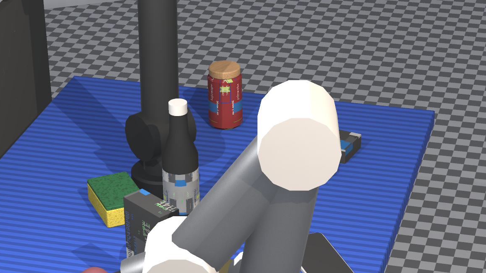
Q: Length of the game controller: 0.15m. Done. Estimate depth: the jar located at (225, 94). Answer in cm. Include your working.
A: Real size ≈ 13.0 cm
Edge pixels: (224, 60), (225, 129)
Apparent size = sqrt((225 - 224)^2 + (129 - 60)^2) = 69 px
Focal length ≈ 1430 px
Distance from the camera = focal length * real size / apparent size = 1430 * 13.0 / 69 = 269.4 cm
